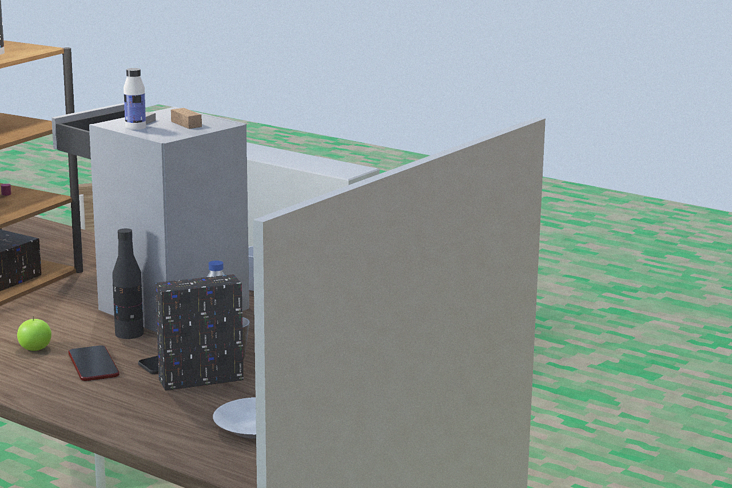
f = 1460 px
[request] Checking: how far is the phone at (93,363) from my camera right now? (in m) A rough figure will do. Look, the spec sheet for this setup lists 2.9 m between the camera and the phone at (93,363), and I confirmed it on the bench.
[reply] 2.9
